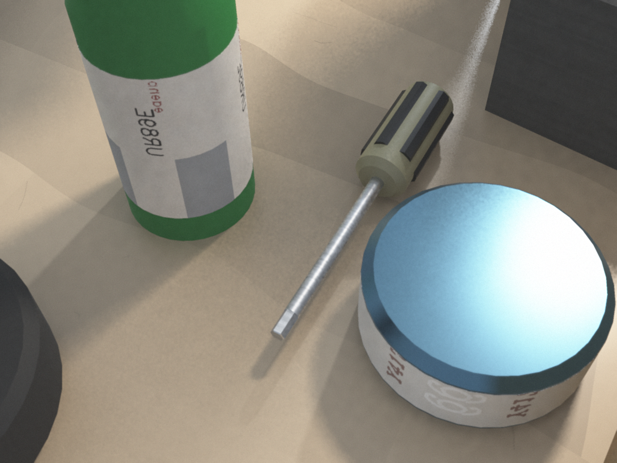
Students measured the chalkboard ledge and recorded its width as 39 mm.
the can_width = 83 mm
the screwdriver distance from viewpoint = 306 mm
